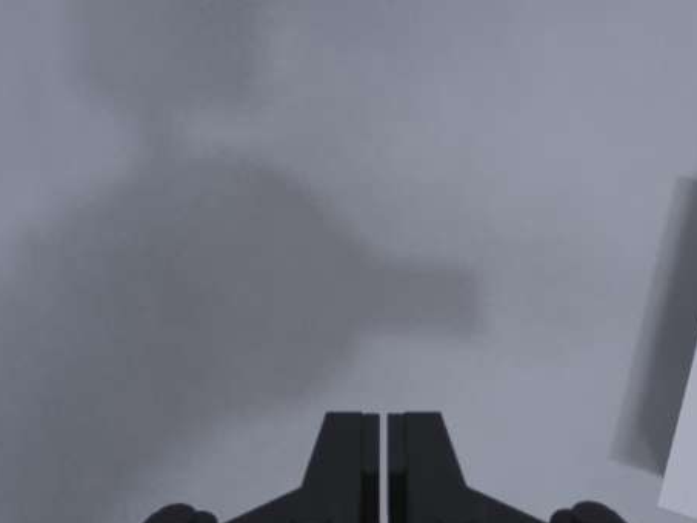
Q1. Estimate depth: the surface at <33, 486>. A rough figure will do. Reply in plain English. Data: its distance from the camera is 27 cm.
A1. The camera is 27 cm from the surface at <33, 486>.

